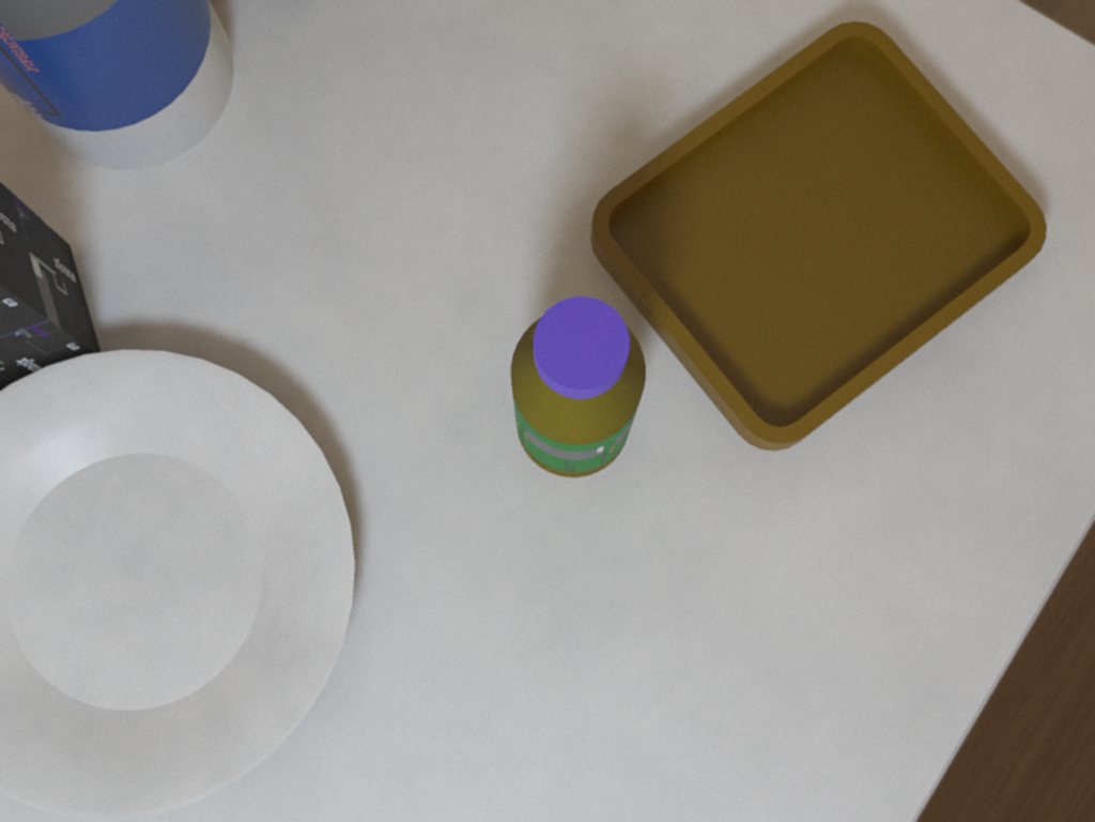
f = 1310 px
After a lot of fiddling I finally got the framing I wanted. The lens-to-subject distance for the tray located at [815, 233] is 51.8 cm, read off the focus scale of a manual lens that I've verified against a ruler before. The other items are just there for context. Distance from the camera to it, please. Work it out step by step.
Depth ≈ 51.8 cm (as stated)
Answer: 51.8 cm
